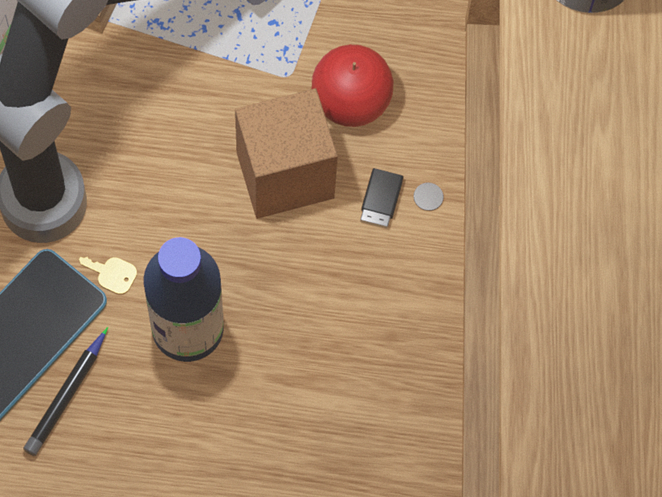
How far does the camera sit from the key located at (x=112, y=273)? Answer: 159 centimeters
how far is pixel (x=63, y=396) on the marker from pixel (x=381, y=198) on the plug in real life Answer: 30 centimeters
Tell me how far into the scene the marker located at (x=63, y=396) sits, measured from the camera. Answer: 154 centimeters
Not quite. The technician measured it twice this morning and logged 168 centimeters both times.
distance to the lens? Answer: 168 centimeters
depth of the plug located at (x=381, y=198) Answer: 175 centimeters
